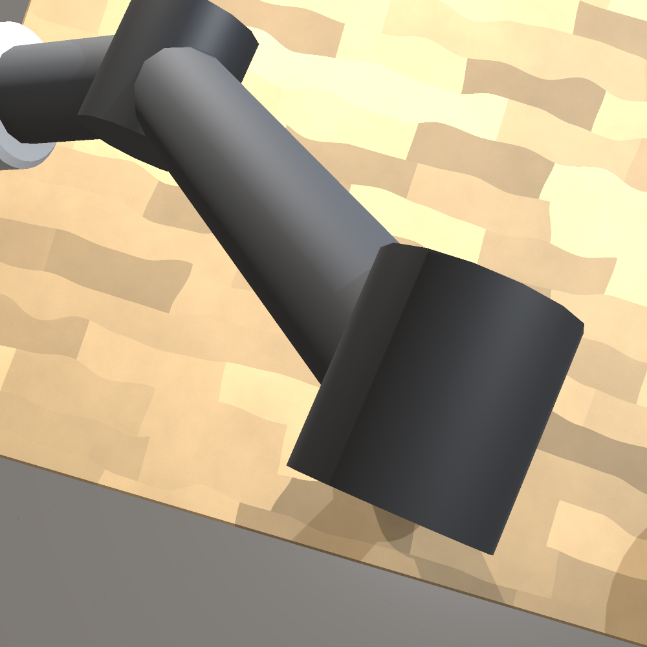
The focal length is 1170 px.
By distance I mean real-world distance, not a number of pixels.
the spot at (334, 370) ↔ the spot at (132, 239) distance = 0.615 meters
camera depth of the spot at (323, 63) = 0.881 meters
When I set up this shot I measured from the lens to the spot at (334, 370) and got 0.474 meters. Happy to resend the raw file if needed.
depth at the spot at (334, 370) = 0.474 meters
